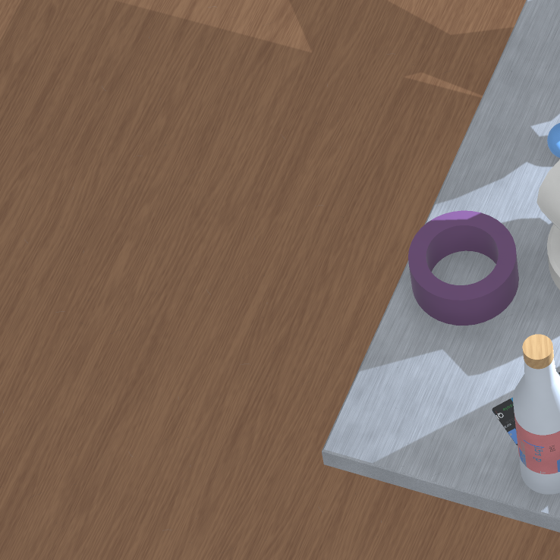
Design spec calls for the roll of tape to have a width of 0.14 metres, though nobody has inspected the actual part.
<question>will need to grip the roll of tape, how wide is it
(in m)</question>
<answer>0.11 metres</answer>
